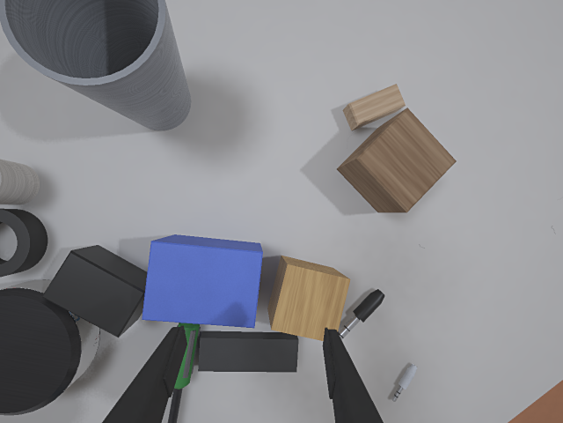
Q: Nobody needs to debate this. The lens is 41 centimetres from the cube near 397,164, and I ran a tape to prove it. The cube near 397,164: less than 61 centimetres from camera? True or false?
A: true
